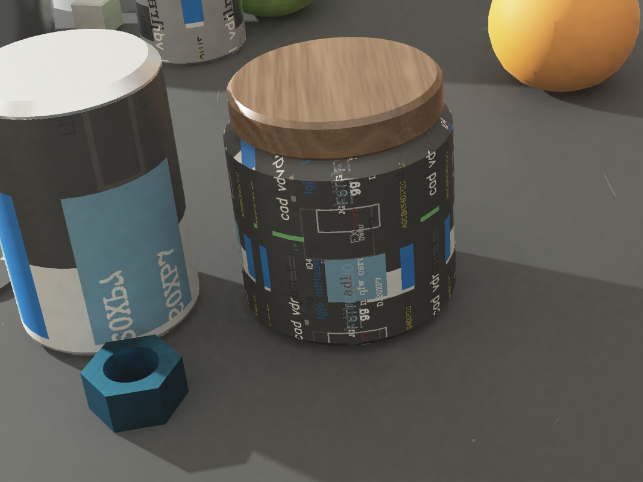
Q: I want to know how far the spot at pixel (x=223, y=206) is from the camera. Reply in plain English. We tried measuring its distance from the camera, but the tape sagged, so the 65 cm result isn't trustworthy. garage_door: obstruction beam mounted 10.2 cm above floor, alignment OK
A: The range from the camera to the spot at pixel (x=223, y=206) is 52 cm.
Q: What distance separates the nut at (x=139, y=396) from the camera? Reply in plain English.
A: The nut at (x=139, y=396) sits 38.1 cm from the camera.
